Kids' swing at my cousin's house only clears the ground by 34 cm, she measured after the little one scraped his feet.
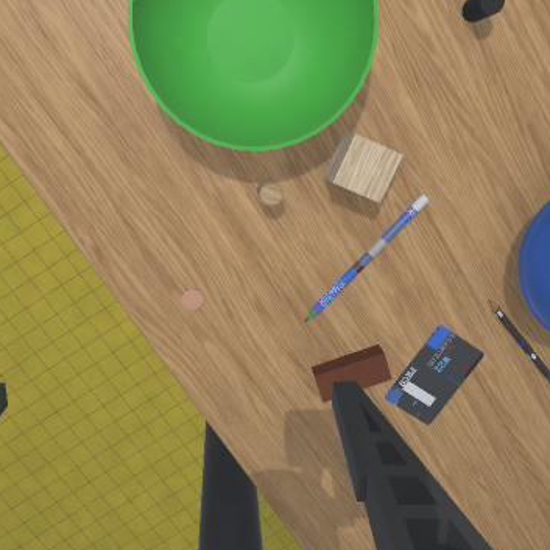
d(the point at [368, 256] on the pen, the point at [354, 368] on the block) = 10 cm
